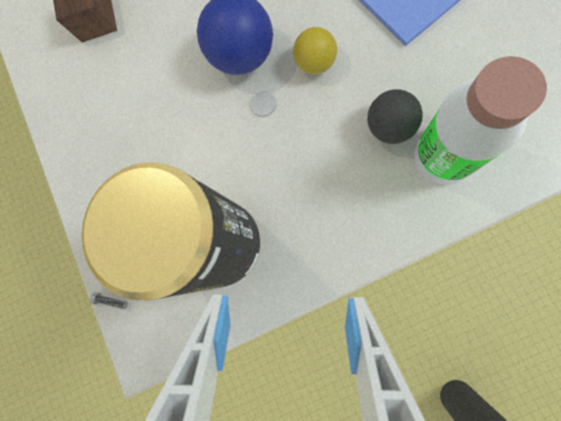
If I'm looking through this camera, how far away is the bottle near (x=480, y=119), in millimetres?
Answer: It's about 186 mm away.
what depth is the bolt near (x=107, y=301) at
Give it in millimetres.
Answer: Depth: 301 mm.
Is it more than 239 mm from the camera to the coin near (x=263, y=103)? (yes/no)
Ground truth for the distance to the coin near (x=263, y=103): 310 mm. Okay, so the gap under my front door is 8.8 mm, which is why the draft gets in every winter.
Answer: Yes
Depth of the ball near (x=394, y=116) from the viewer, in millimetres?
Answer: 258 mm.
